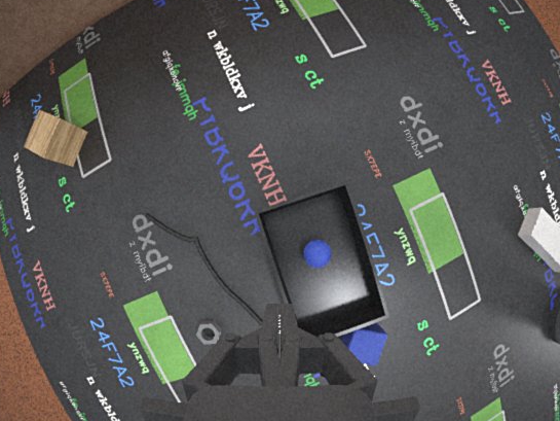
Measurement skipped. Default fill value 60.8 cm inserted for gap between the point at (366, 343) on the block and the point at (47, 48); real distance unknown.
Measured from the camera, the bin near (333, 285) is 34.9 cm away.
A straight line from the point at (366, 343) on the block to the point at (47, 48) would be 67.6 cm long.
